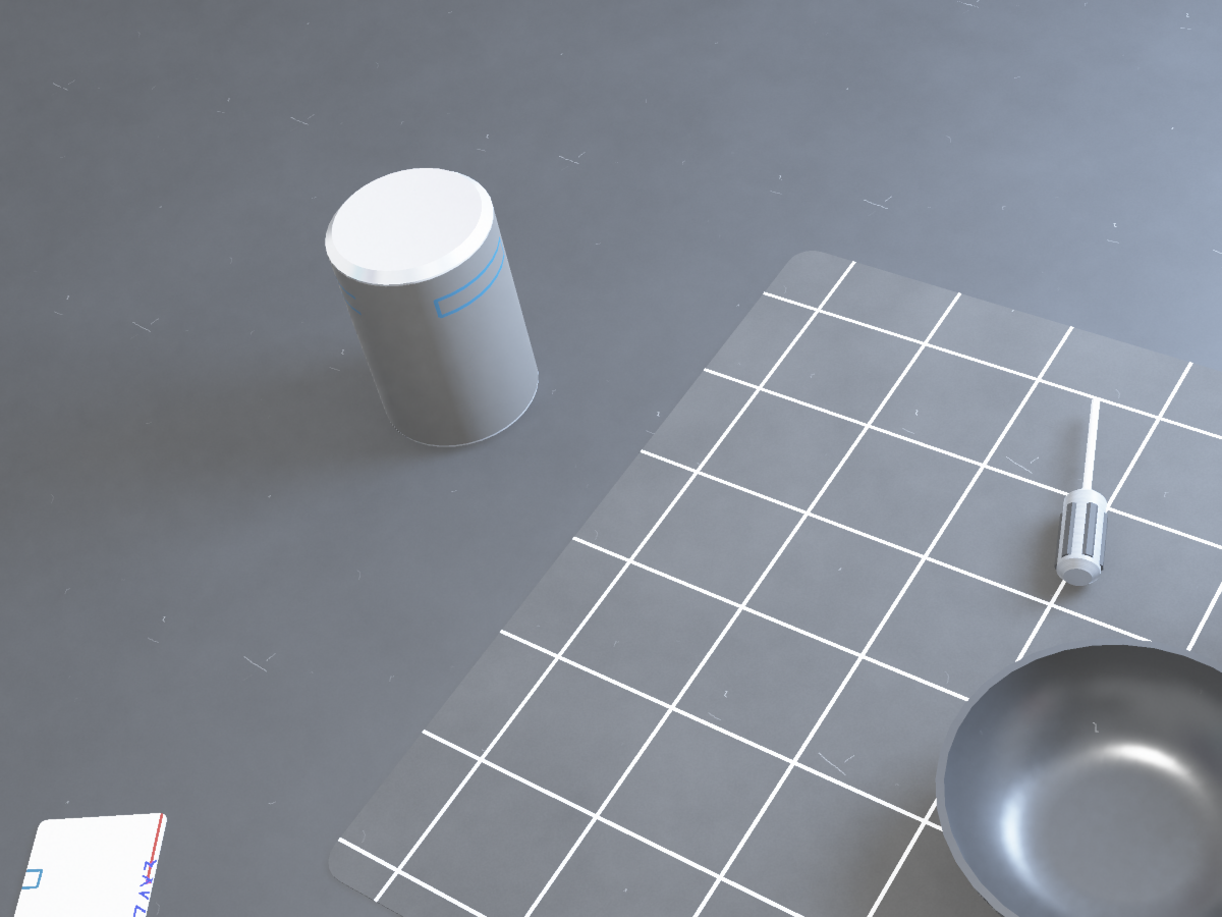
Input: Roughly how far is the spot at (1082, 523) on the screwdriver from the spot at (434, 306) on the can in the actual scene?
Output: 28.2 centimeters
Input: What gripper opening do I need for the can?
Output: 7.2 centimeters
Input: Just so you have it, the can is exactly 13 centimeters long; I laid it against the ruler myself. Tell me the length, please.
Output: 13 centimeters
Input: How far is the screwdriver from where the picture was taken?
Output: 76.3 centimeters
